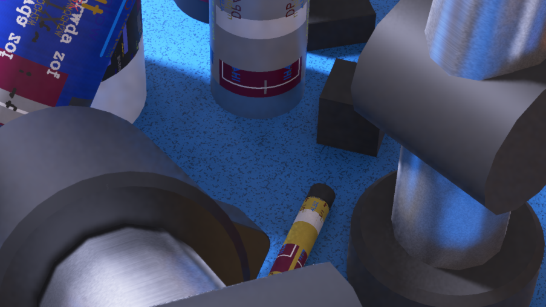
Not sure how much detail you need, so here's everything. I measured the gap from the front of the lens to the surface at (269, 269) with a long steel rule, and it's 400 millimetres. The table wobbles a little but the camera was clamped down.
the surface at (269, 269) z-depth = 400 millimetres
